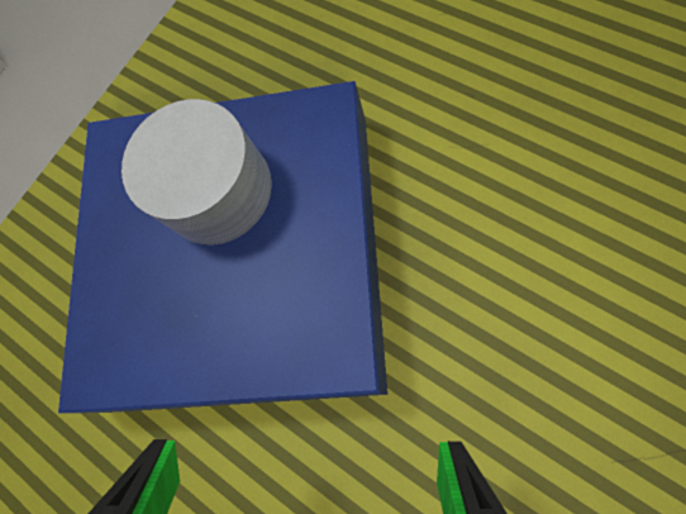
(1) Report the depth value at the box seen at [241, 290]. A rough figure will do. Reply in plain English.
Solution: The box seen at [241, 290] has a depth from the camera of 18 centimetres.
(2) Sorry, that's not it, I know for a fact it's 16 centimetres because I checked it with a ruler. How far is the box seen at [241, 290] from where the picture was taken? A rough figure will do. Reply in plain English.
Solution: The box seen at [241, 290] is at a depth of 16 centimetres.
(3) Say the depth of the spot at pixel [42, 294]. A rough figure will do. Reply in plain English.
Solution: The camera sees the spot at pixel [42, 294] at a depth of 20 centimetres.
